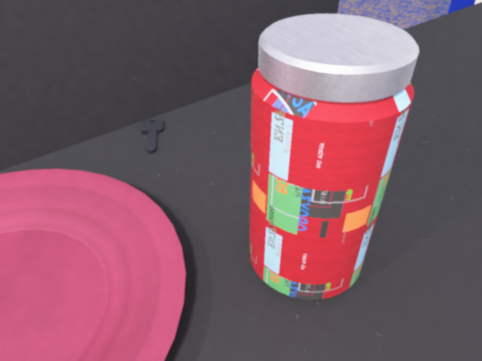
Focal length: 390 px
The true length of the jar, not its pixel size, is 147 millimetres.
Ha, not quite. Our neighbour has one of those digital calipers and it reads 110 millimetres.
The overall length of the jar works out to 110 millimetres.
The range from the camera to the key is 269 millimetres.
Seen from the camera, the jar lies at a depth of 115 millimetres.
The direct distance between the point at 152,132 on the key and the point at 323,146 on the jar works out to 177 millimetres.
